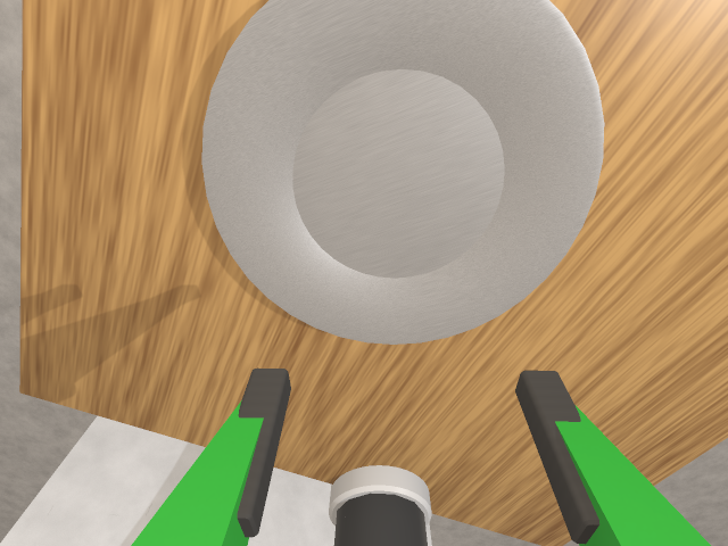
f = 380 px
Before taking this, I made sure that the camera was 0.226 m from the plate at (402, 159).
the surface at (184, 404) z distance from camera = 0.346 m
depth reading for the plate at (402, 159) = 0.226 m
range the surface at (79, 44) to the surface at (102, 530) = 0.609 m
